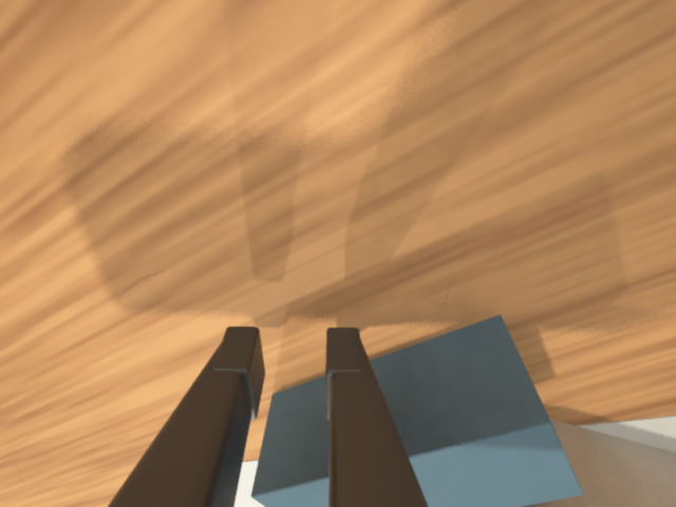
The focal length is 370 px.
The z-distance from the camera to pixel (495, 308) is 11 centimetres.
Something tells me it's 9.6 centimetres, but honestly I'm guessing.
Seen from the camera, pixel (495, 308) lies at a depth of 11 centimetres.
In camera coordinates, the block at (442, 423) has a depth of 9.5 centimetres.
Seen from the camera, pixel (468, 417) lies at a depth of 9.3 centimetres.
